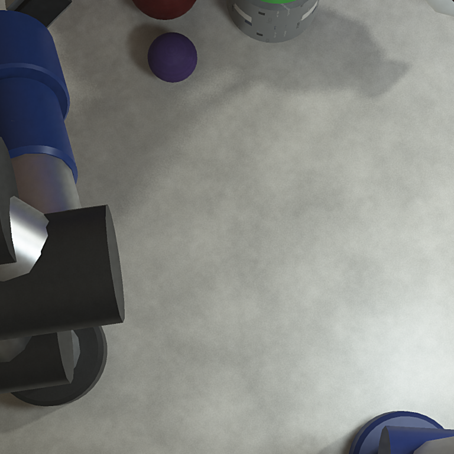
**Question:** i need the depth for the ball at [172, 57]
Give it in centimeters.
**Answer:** about 88.5 centimetres

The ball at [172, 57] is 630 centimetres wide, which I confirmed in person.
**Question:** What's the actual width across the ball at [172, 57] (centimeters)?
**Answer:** Roughly 4.2 centimetres. The 630 centimetres figure must have the wrong number or unit.

